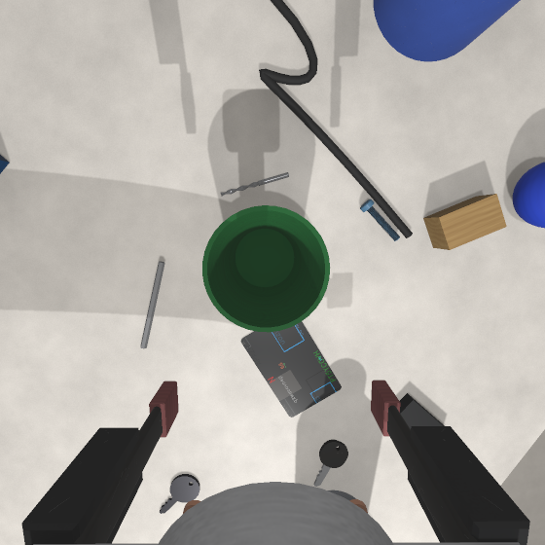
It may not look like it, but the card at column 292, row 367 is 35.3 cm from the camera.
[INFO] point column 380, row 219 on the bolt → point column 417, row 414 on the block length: 20.7 cm
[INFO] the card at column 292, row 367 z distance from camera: 35.3 cm
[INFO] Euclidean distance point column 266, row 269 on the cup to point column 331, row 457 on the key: 22 cm
